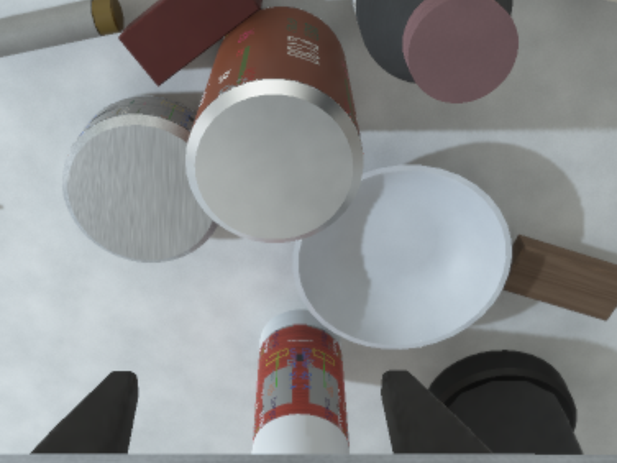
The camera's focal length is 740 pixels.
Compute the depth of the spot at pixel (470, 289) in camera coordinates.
42.3 centimetres
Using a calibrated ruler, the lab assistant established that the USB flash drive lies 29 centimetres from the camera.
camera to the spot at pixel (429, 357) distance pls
46.9 centimetres
